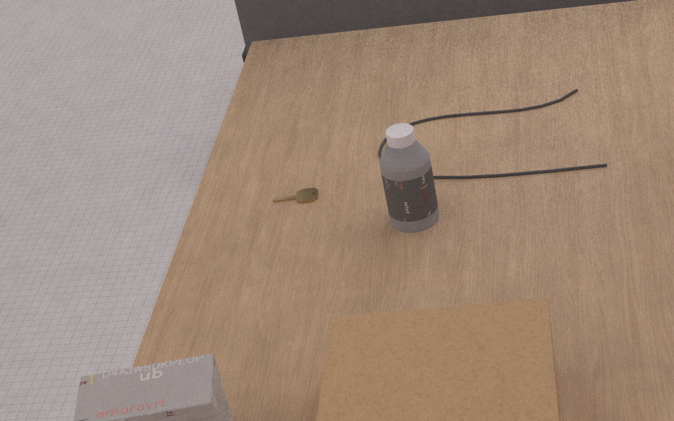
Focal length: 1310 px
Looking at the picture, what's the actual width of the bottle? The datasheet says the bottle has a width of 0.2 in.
I think there's been a mix-up: it looks like 0.2 ft, not 0.2 in.
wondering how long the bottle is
about 0.4 ft
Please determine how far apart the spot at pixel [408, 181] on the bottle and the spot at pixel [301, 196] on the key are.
about 0.6 ft
